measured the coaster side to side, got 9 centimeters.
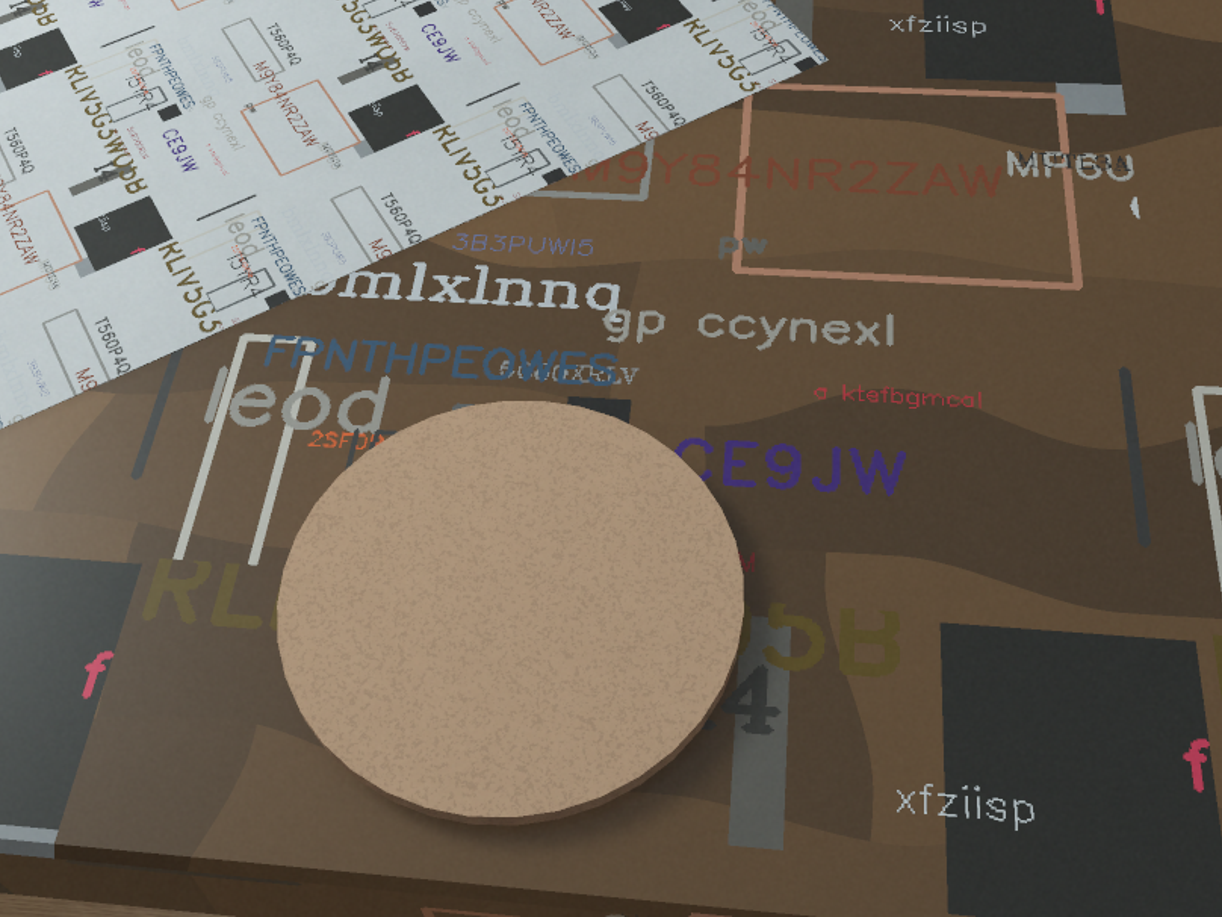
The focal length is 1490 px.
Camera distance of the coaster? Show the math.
Physical span = 9.0 cm, as given
Edge pixels: (277, 613), (743, 613)
Span in pixels = 743 - 277 = 466 px
Depth = focal length · physical span / span in pixels = 1490 · 9.0 / 466 = 28.8 cm
